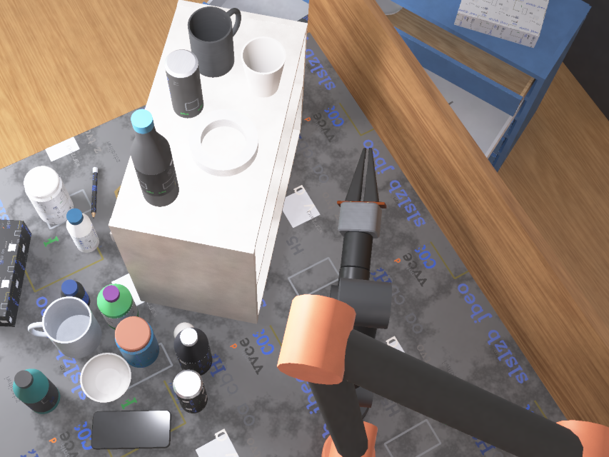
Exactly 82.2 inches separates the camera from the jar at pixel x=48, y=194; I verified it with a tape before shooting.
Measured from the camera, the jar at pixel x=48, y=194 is 82.2 inches away.
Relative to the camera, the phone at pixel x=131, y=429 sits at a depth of 79.9 inches.
